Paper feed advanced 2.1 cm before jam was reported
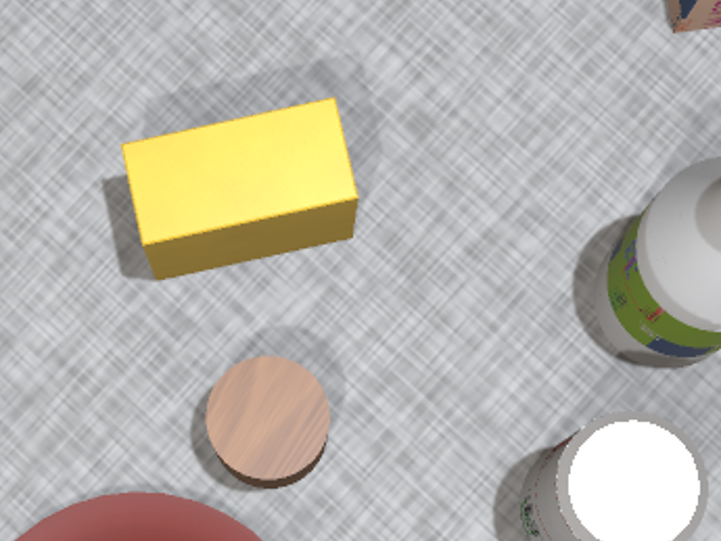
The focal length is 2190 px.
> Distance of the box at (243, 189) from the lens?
~83.3 cm.
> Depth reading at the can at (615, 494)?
~77.4 cm.
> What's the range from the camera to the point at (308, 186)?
~83.4 cm.
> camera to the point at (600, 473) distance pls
~77.5 cm.
